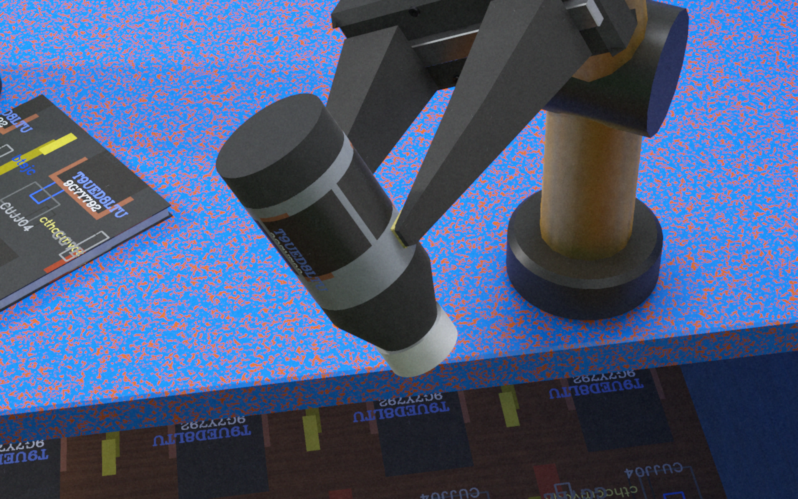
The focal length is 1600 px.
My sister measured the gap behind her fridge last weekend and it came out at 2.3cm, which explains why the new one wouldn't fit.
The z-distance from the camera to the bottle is 57cm.
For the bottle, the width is 4.4cm.
